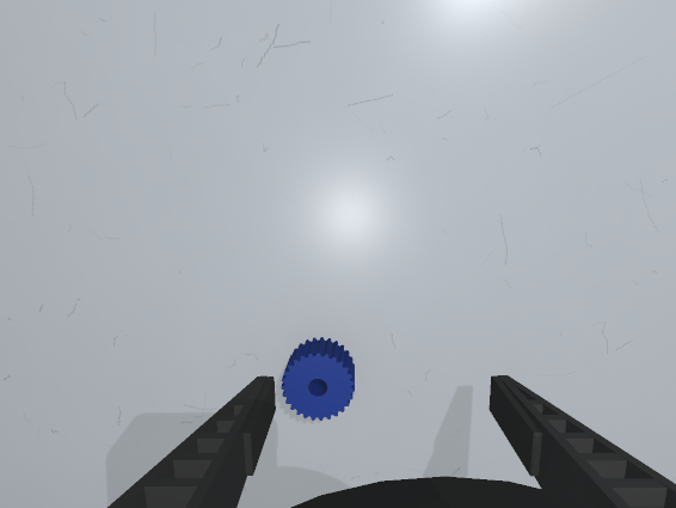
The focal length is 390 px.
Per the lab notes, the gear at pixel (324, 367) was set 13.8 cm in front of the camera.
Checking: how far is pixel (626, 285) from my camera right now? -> The depth of pixel (626, 285) is 14.3 cm.
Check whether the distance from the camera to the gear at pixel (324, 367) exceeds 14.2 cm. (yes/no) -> No.
